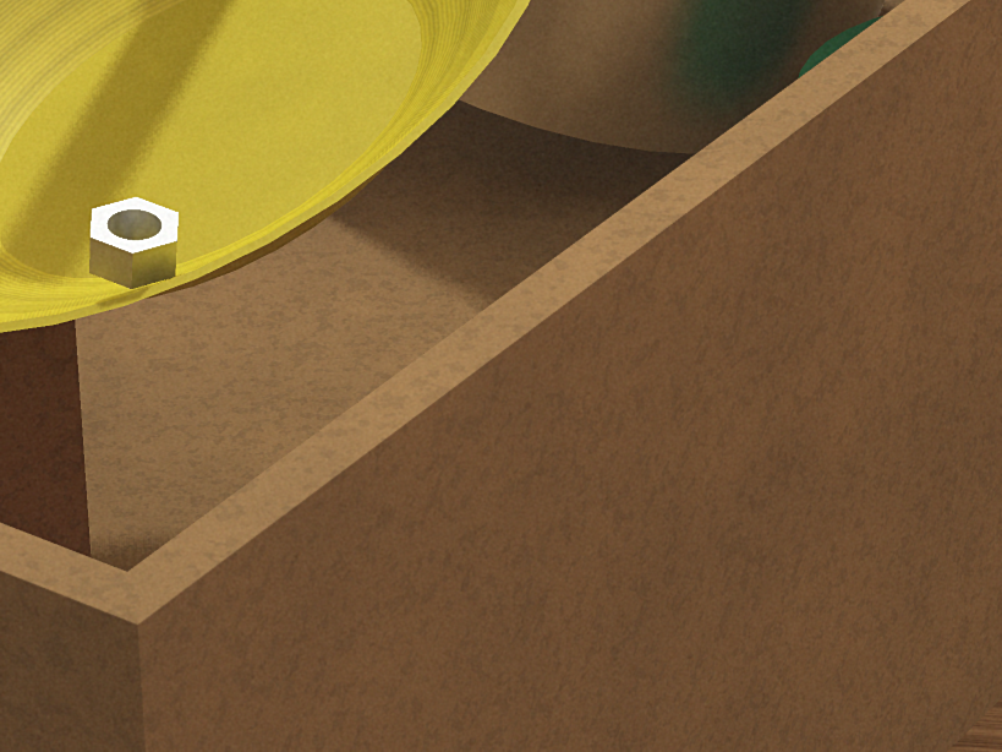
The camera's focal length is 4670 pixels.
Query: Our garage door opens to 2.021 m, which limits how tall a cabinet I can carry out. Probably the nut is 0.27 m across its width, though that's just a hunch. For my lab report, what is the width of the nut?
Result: 0.016 m
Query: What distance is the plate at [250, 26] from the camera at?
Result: 0.965 m
